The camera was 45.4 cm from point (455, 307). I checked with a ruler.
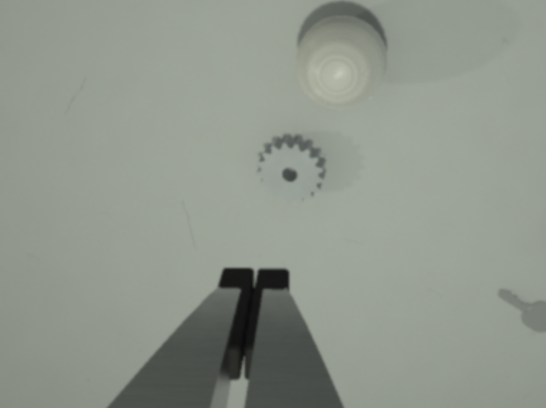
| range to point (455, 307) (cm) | 45.4 |
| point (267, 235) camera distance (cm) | 45.7 |
